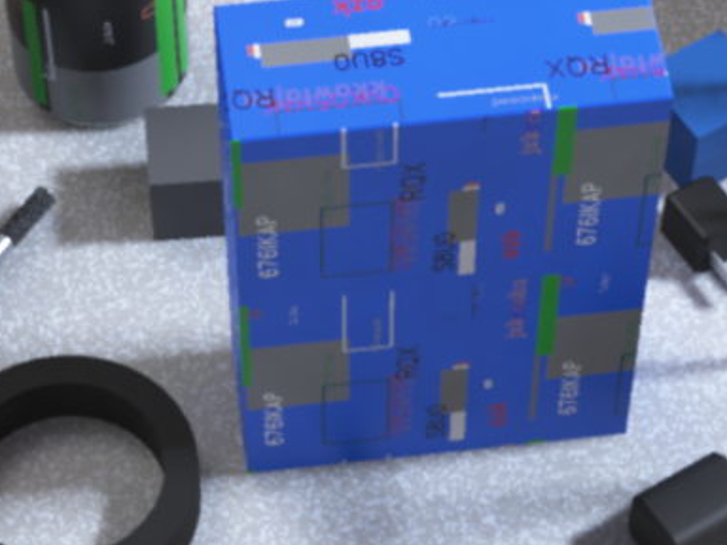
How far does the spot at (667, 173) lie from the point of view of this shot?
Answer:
That's 125.4 centimeters.
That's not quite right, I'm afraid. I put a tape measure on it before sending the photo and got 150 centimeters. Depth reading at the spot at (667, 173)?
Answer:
Depth: 150 centimeters.
